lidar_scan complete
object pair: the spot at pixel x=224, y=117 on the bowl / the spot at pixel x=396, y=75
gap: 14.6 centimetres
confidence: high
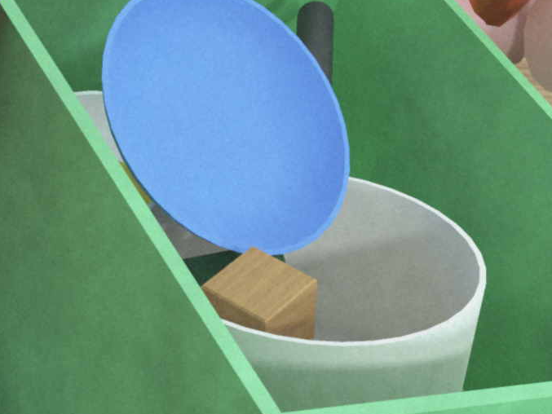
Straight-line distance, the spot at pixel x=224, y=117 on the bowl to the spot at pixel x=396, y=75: 14.6 centimetres.
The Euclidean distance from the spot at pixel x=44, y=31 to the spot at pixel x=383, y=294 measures 19.5 centimetres.
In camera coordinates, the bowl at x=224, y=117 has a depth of 71.7 centimetres.
